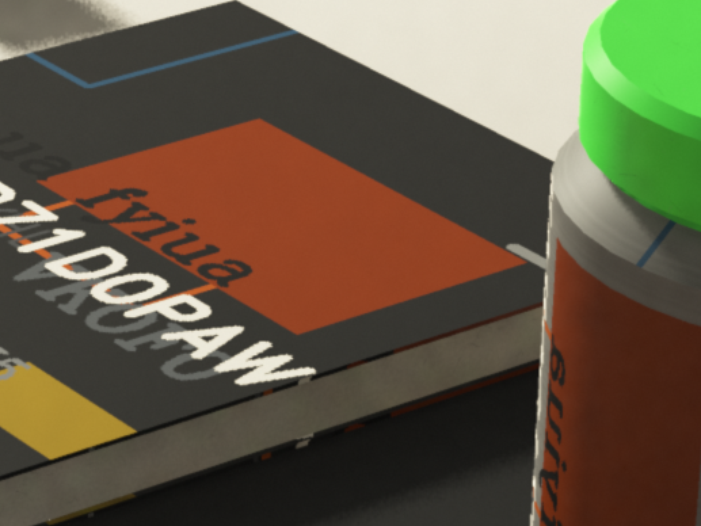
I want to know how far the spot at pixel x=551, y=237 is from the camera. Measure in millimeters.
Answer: 574 mm
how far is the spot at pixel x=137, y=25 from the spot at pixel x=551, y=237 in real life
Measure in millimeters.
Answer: 352 mm
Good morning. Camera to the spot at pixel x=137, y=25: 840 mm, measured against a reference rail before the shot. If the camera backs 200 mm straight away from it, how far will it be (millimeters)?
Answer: 1040 mm
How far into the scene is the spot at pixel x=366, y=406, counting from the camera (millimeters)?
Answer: 719 mm
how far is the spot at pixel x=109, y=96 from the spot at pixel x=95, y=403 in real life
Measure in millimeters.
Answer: 124 mm
